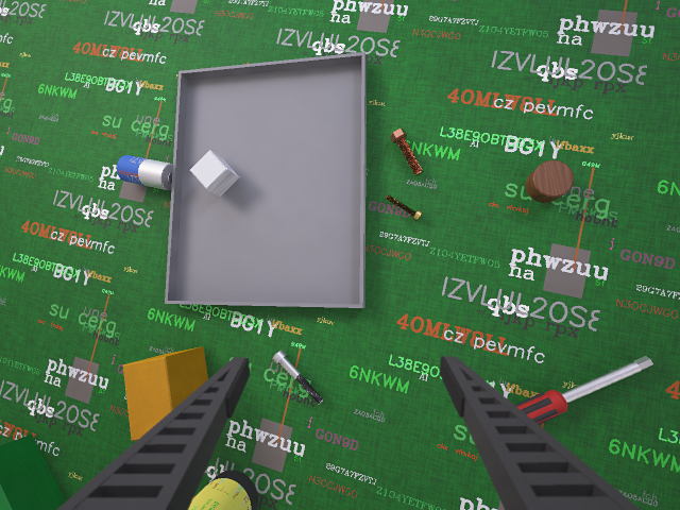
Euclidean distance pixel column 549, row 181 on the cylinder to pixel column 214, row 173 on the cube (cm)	28.1
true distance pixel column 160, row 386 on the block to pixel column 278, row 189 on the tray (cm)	19.3
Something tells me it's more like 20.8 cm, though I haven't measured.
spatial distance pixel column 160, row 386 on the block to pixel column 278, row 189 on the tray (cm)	19.3
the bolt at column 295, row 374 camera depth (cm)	31.8
